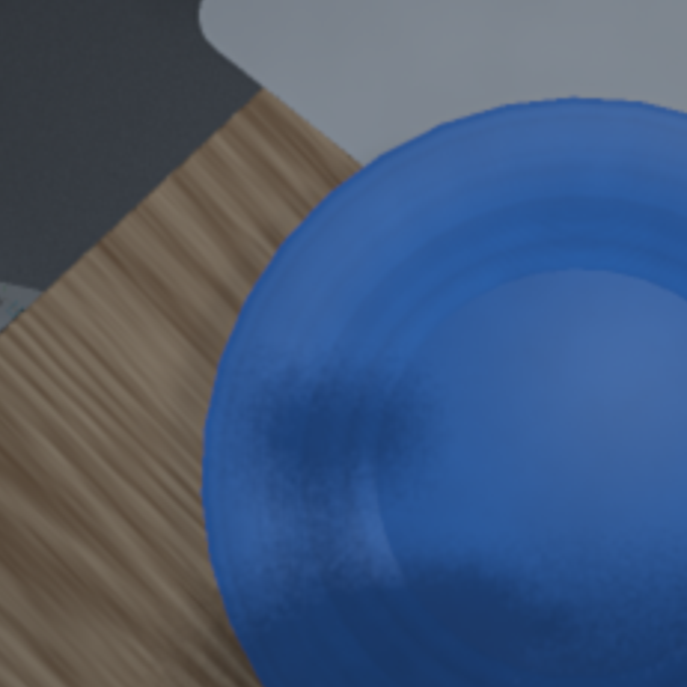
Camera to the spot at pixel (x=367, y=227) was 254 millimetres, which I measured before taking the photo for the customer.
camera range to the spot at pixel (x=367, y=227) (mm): 254
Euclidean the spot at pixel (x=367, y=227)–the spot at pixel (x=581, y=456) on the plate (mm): 115
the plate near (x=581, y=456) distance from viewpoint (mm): 241
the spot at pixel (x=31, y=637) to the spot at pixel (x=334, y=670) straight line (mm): 121
